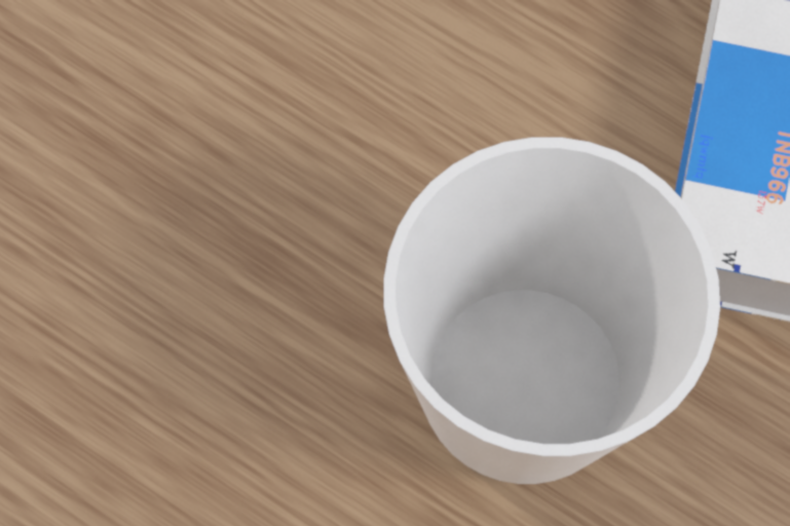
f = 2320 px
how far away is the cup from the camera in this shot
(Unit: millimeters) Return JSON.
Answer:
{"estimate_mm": 689}
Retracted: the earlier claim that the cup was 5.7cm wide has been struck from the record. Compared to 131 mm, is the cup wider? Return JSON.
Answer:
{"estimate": false}
